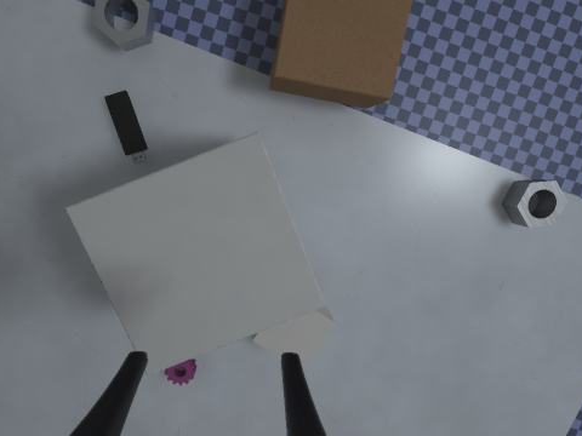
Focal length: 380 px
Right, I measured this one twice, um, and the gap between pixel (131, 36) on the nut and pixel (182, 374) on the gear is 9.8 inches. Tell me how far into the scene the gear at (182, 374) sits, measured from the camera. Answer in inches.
It's 11.5 inches away.
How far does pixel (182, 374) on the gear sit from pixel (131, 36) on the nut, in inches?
It comes to 9.8 inches.
